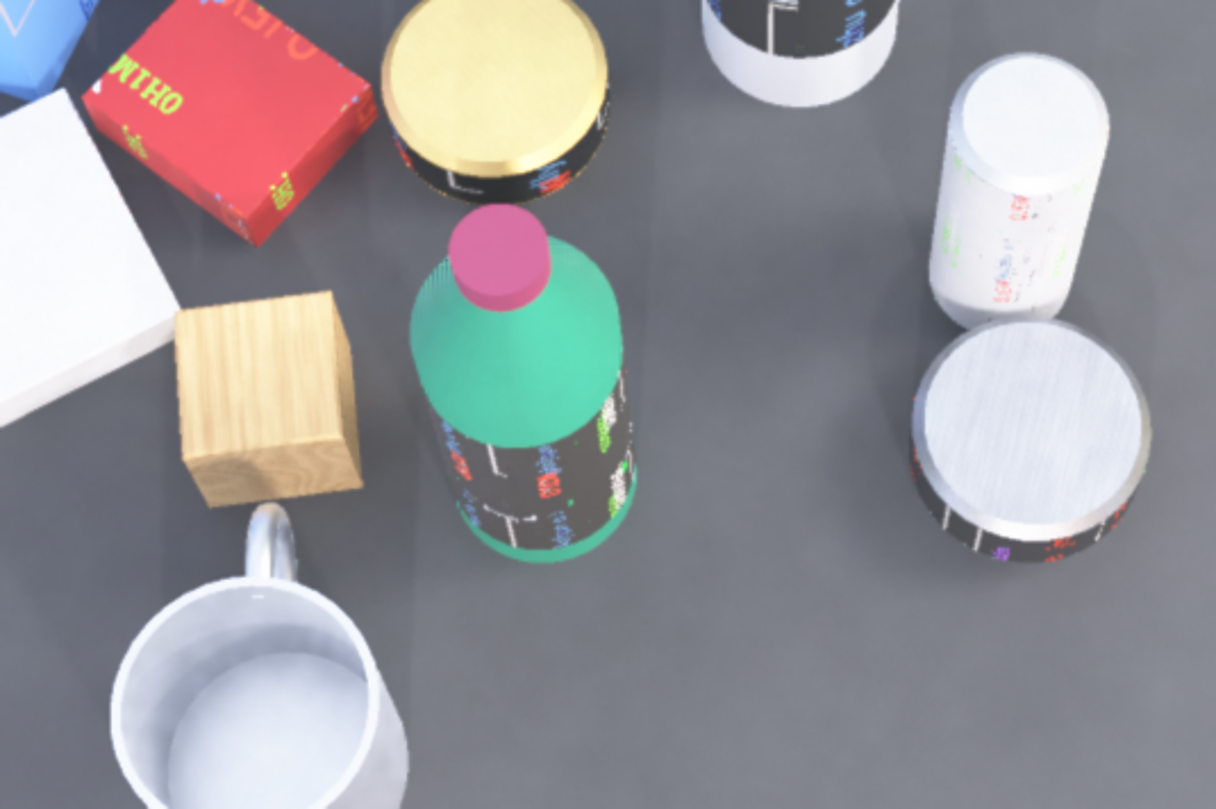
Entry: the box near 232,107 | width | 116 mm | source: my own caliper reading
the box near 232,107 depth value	1424 mm
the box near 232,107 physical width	116 mm
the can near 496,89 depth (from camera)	1416 mm
